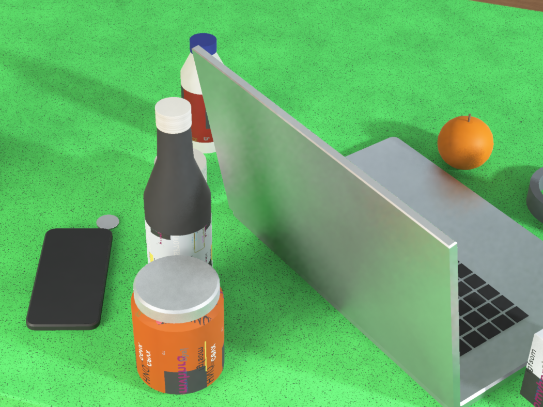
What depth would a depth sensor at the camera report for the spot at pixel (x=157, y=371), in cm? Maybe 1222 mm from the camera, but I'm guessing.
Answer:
91.5 centimeters
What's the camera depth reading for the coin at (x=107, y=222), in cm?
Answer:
111.9 centimeters
